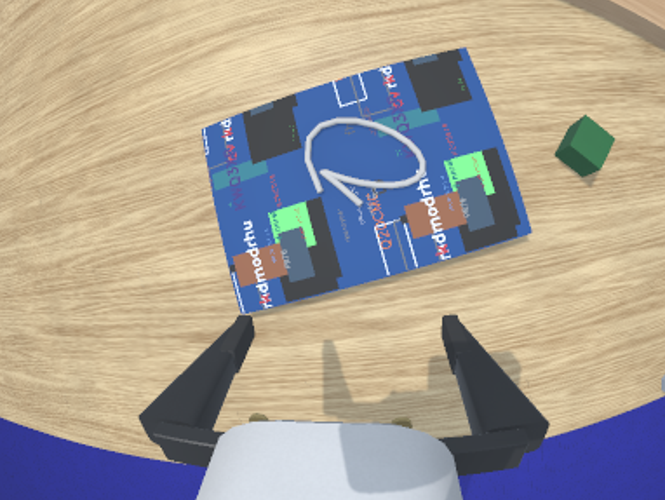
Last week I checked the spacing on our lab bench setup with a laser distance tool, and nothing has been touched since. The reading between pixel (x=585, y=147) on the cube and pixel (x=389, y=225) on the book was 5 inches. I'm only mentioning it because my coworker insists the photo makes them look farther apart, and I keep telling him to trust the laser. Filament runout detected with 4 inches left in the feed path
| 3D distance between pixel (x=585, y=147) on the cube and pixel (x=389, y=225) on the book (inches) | 5 |
